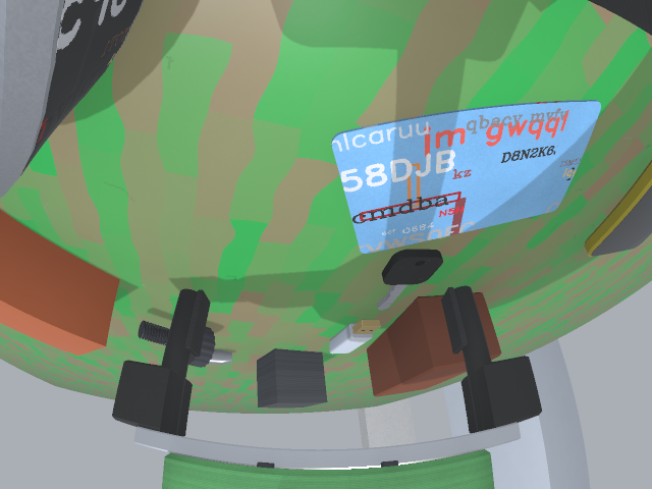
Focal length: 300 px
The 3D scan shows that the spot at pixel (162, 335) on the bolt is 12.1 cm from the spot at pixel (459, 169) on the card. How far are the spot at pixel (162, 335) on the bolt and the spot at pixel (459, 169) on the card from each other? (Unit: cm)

12.1 cm

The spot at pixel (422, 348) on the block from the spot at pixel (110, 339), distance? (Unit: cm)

17.4 cm

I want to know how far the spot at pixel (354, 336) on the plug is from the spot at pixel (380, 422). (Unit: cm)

153.8 cm

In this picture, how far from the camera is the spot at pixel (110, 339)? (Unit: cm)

14.5 cm

